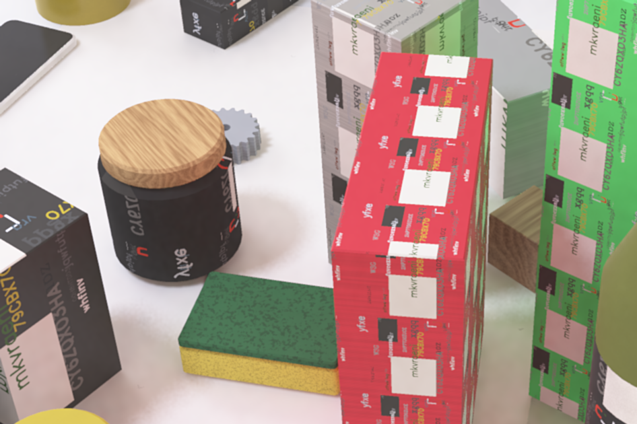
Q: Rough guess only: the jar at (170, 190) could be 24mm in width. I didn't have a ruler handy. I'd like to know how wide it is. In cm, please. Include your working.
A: Distance from the camera ≈ 87.3 cm
Endpoints: (103, 198), (235, 182)
Size in the image = √((235 - 103)² + (198 - 182)²) = 133 px
Focal length ≈ 1370 px
True size = distance from the camera × size in the image / focal length = 87.3 × 133 / 1370 = 8.5 cm
